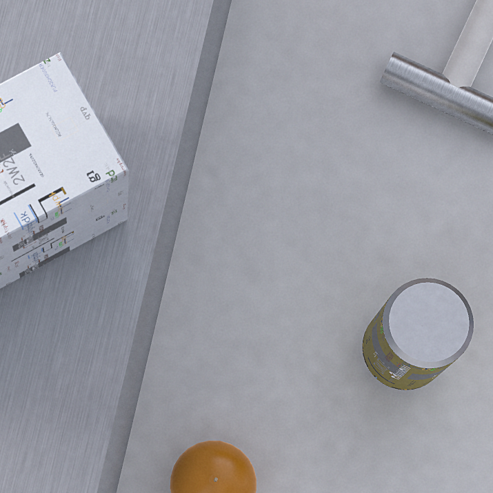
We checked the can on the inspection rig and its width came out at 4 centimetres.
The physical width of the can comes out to 4 centimetres.
